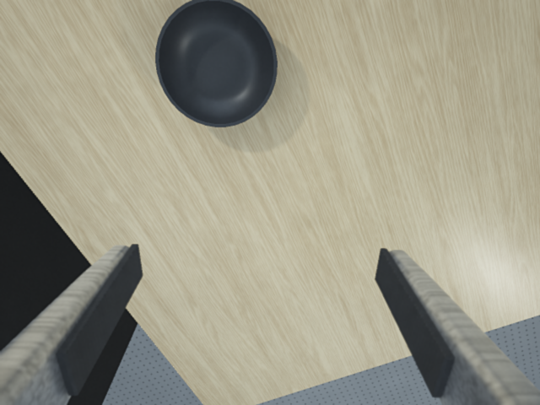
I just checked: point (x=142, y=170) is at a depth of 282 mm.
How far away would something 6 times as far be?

1692 mm

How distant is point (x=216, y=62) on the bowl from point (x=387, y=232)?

Approximately 208 mm

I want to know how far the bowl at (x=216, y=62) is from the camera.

Approximately 246 mm

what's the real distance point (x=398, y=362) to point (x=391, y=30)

Approximately 1368 mm

